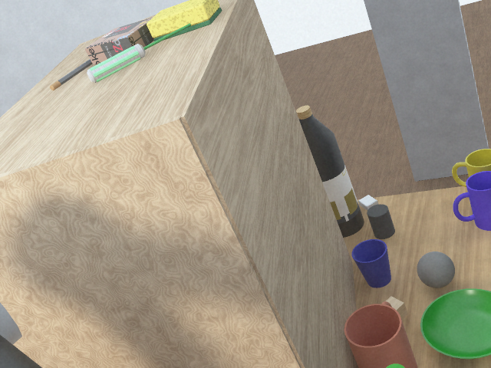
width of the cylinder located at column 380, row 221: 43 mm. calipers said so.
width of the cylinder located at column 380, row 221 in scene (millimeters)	43
